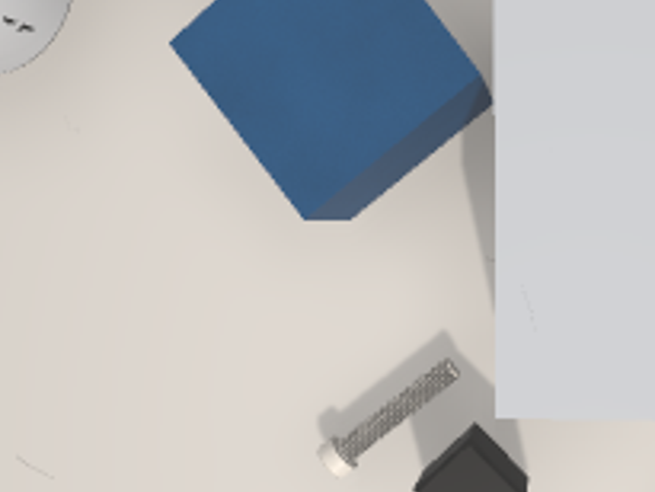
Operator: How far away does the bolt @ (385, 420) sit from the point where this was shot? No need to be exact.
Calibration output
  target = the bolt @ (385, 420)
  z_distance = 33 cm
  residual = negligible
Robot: 33 cm
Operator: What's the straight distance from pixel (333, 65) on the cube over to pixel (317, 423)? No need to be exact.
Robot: 14 cm
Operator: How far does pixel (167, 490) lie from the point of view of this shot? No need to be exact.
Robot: 36 cm
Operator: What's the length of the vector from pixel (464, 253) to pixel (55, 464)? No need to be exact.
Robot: 19 cm
